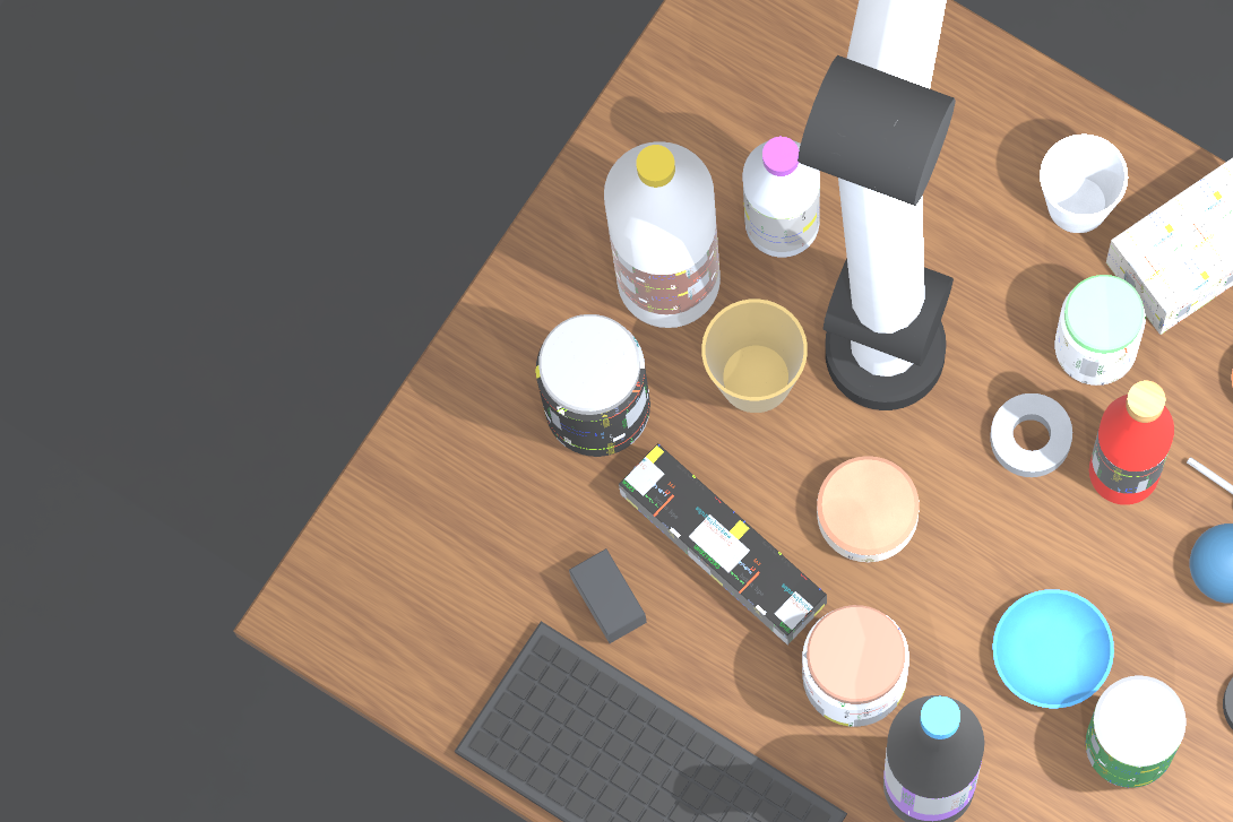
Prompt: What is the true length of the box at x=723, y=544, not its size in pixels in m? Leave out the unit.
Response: 0.19

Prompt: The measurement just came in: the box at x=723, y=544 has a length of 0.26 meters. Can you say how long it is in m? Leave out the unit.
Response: 0.26

